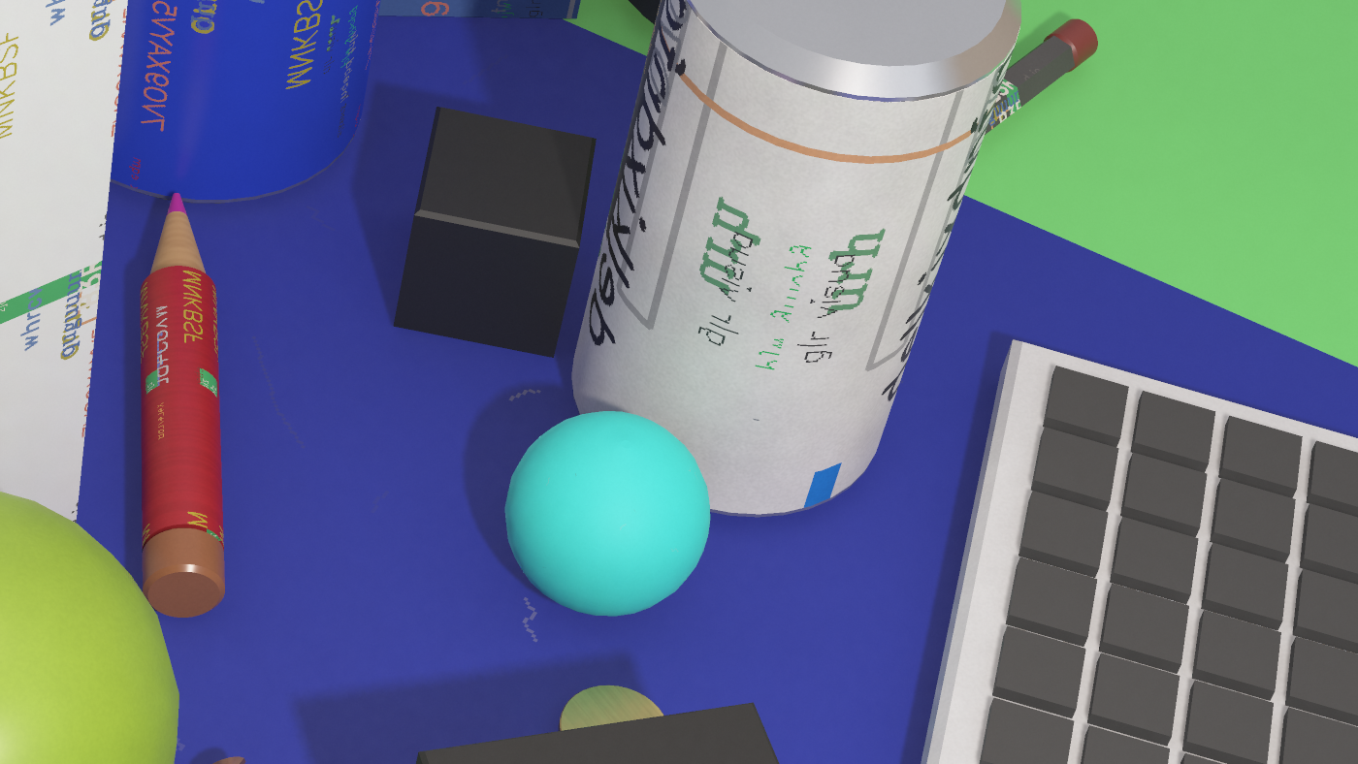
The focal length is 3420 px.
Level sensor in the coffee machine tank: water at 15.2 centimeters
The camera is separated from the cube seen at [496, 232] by 69.3 centimeters.
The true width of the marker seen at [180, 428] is 1.5 centimeters.
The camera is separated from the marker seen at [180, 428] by 66.3 centimeters.
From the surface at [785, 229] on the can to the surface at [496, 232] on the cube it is 8.1 centimeters.
